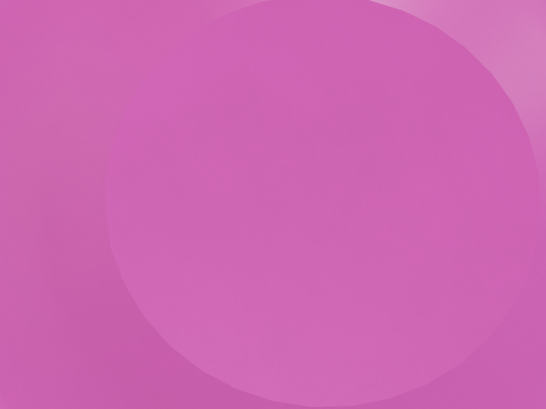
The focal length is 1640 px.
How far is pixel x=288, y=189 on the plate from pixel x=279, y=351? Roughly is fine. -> About 0.04 meters
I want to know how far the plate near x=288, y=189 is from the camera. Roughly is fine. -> About 0.38 meters
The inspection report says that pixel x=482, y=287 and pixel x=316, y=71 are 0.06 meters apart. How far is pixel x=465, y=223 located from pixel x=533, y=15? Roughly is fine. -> About 0.05 meters
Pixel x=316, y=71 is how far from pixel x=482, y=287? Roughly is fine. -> 0.06 meters
